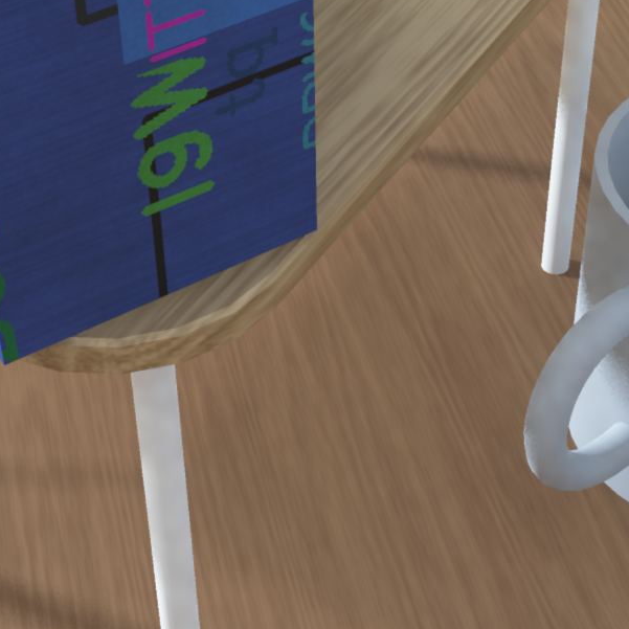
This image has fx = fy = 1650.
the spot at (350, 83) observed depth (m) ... 0.315
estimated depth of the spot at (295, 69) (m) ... 0.257
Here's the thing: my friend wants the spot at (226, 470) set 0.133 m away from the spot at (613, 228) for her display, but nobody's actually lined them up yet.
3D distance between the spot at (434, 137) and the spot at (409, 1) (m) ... 0.215
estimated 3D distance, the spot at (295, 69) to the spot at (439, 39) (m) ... 0.076
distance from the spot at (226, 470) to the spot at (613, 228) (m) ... 0.123
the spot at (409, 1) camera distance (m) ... 0.336
